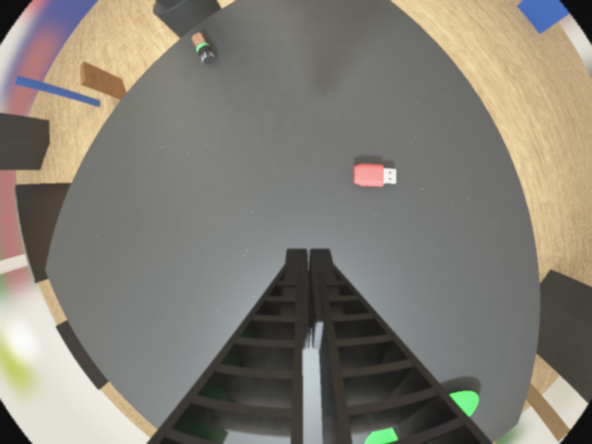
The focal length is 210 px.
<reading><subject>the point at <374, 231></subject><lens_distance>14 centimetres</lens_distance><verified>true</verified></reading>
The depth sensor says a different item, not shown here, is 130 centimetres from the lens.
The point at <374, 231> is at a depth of 14 centimetres.
